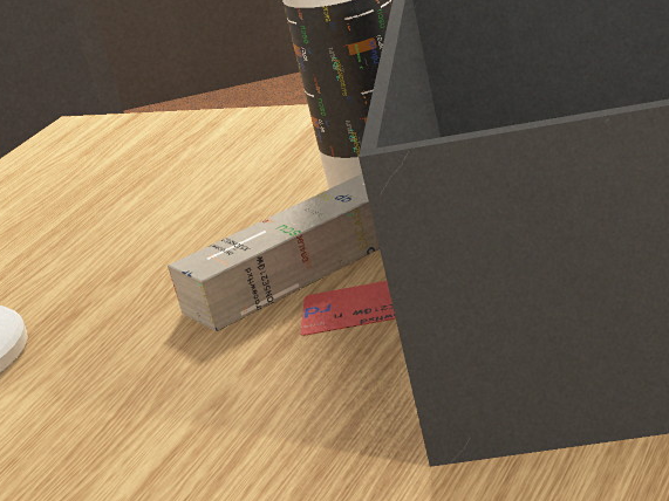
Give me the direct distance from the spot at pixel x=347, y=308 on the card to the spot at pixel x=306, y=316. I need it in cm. Approx. 2.6 centimetres.
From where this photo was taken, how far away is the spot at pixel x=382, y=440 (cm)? Approx. 77.6 centimetres.
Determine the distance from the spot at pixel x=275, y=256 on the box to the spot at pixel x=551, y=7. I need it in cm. Approx. 23.4 centimetres.
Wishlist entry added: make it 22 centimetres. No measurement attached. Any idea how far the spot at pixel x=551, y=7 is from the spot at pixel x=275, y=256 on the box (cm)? Approx. 23.4 centimetres.
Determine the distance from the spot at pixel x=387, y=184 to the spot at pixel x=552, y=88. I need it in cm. Approx. 31 centimetres.
